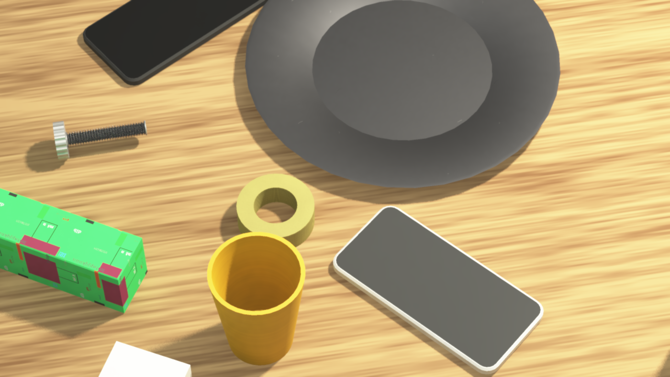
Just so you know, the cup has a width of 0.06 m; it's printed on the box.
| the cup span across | 0.06 m |
